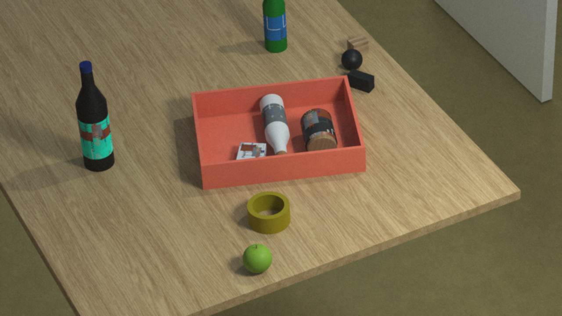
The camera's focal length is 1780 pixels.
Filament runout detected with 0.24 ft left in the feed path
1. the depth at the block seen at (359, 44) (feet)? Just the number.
15.4
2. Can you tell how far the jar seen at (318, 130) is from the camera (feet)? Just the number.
14.3
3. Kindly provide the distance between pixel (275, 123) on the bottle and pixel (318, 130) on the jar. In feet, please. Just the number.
0.4
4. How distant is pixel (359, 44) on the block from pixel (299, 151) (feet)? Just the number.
1.4
